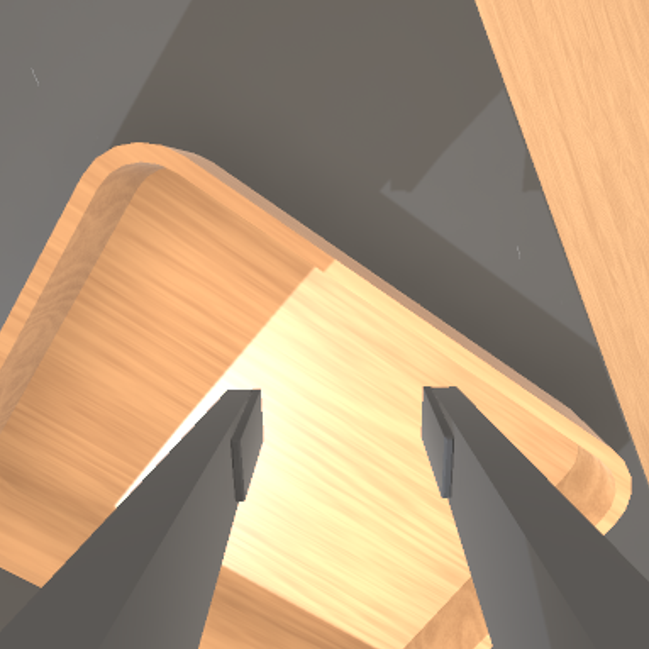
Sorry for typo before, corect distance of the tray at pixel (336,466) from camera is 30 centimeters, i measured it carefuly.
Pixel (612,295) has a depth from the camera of 106 centimeters.
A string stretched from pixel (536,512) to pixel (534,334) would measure 21 centimeters.
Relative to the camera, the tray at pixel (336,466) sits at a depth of 30 centimeters.
